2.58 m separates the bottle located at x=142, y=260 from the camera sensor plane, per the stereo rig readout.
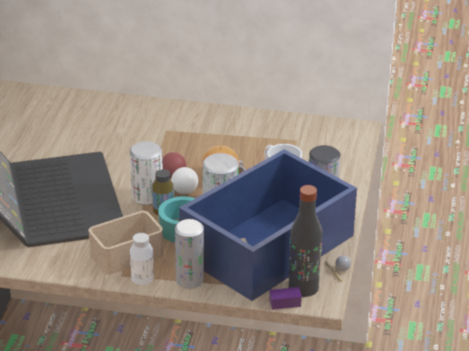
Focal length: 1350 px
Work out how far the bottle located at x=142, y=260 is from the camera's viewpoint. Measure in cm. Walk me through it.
Distance ≈ 258.0 cm (given)
There's nothing to calculate: the depth is 258.0 cm.
